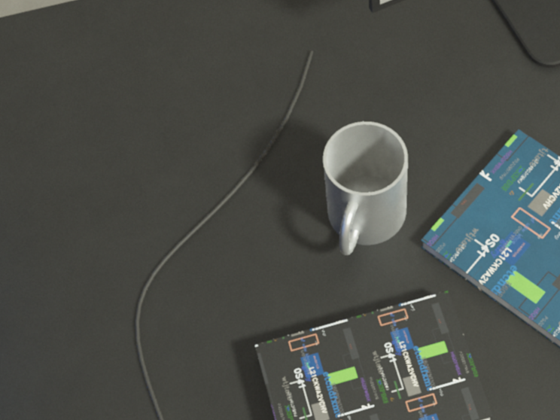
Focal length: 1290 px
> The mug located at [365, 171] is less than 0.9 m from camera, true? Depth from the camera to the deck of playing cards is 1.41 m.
No
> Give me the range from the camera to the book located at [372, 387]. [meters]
About 1.23 m
